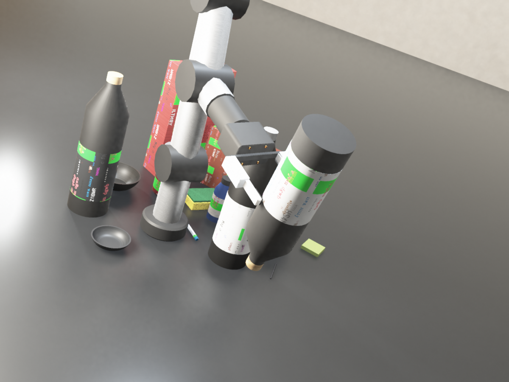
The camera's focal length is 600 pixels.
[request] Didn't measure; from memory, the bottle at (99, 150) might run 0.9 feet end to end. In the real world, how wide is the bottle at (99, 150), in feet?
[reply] 0.3 feet
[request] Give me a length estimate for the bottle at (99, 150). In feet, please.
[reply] 1 foot
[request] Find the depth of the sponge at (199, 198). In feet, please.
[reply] 4.7 feet
